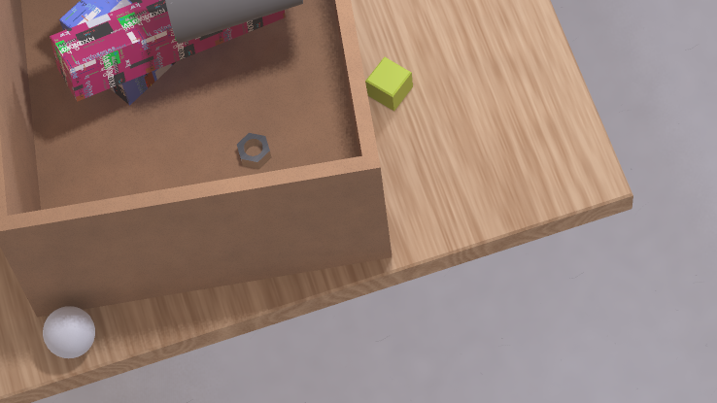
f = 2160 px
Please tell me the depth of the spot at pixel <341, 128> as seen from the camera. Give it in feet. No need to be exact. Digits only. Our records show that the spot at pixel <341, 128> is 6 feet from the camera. 6
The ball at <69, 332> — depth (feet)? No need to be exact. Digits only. 6
